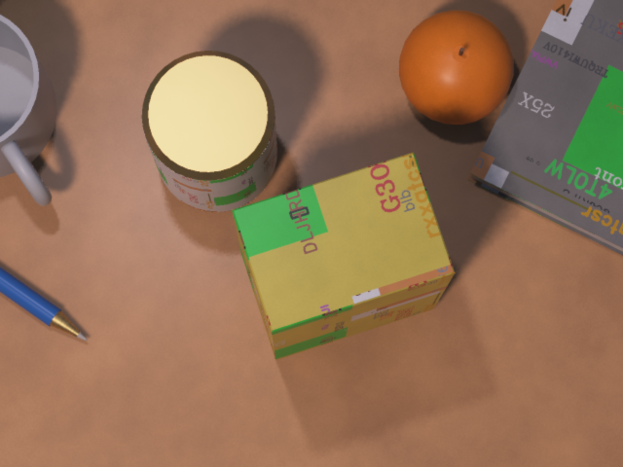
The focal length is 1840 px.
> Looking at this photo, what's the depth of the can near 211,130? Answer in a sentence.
Its depth is about 101.4 centimetres.
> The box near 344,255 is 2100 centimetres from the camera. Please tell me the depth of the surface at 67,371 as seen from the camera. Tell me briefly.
Approximately 110.3 centimetres.
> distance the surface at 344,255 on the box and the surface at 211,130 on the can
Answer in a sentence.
It comes to 11.6 centimetres.
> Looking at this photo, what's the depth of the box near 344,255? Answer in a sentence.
About 95.4 centimetres, going by the photo. Is 2100 centimetres a typo?
